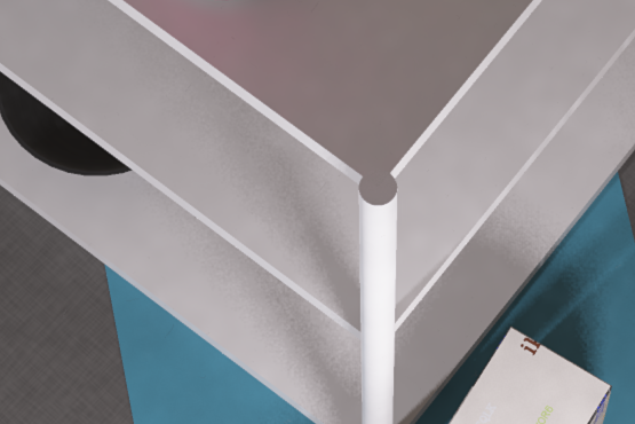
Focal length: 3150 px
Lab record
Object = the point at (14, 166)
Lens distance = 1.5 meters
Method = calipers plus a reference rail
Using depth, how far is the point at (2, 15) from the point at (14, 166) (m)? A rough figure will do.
0.2 meters
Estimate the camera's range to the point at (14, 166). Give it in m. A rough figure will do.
1.5 meters
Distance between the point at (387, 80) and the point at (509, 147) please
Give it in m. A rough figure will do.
0.2 meters
